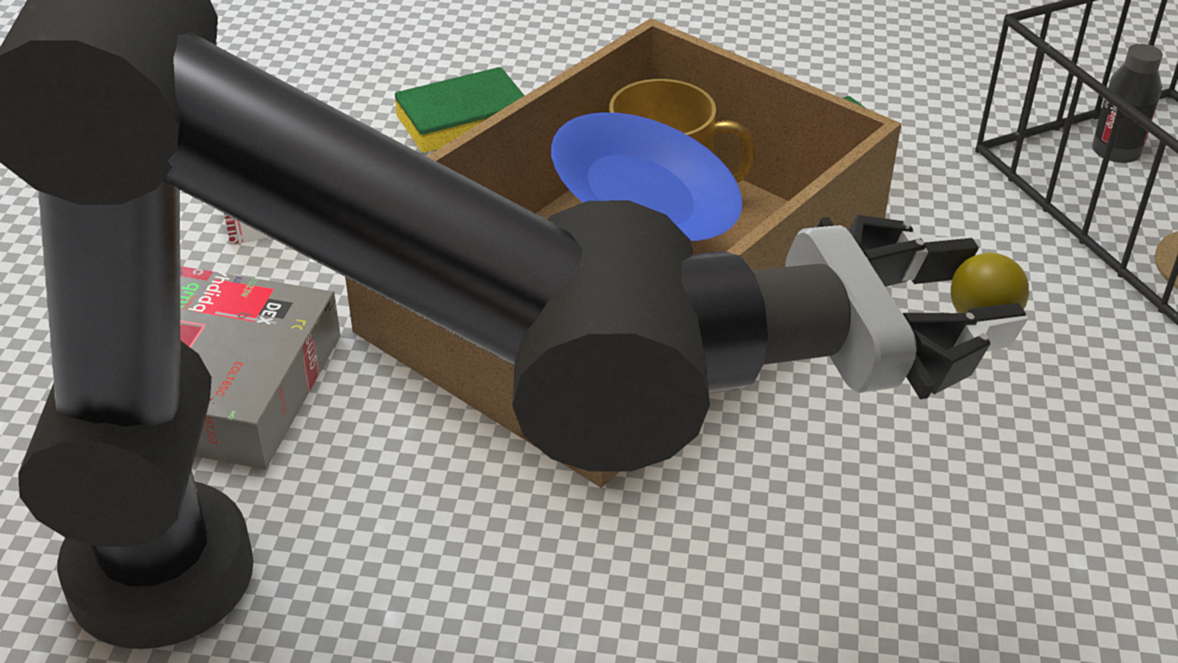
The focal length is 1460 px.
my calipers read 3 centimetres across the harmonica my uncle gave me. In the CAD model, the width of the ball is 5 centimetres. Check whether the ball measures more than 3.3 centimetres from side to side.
Yes.

